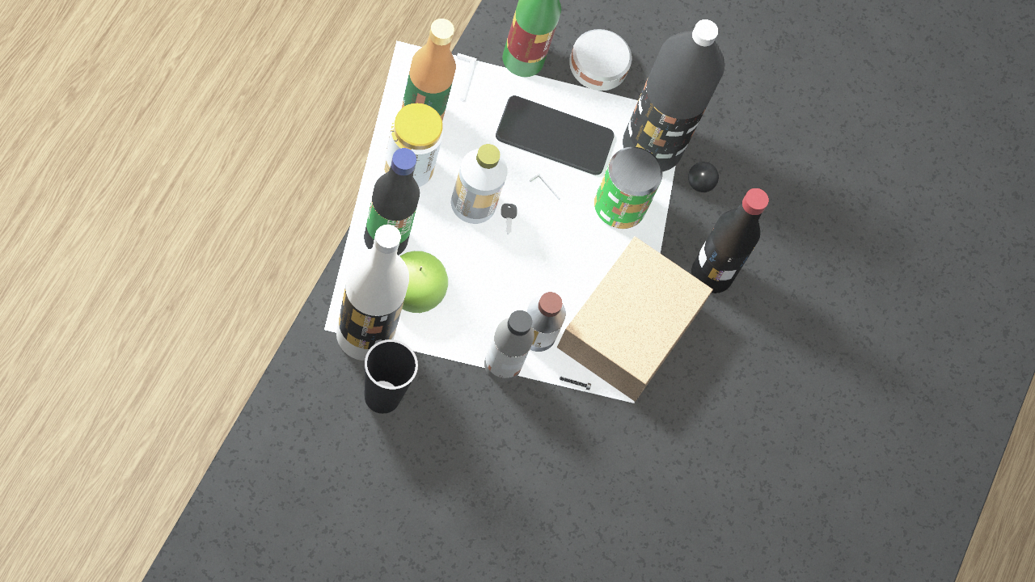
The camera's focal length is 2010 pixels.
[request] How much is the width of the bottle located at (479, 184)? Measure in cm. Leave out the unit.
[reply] 6
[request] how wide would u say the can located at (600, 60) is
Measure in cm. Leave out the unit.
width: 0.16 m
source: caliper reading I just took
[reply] 16
